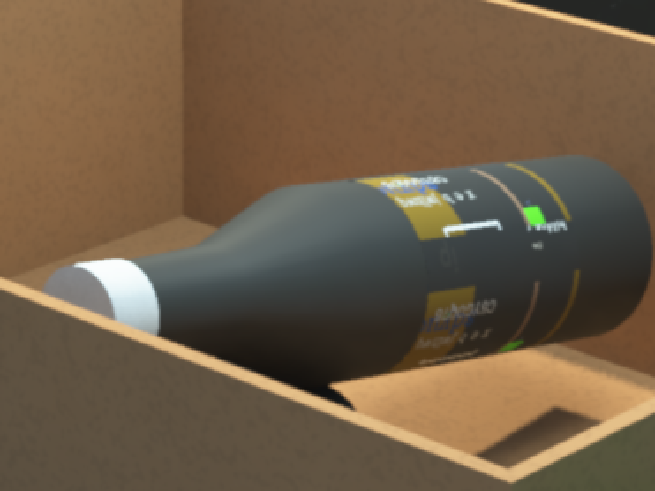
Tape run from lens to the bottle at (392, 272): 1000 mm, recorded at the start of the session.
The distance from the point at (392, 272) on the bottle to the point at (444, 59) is 213 mm.
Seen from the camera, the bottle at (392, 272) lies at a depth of 1000 mm.
